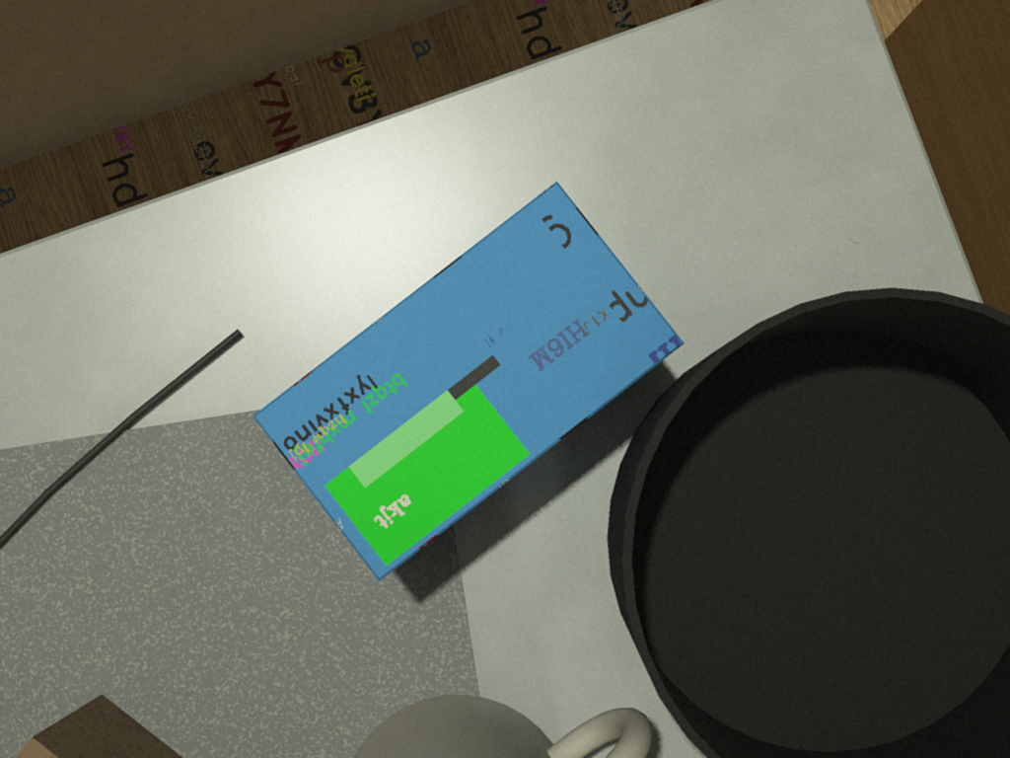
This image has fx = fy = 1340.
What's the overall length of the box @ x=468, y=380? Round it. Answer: I'd put the box @ x=468, y=380 at 13 cm.
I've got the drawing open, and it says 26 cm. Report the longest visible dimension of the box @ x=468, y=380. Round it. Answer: You said it's 26 cm.
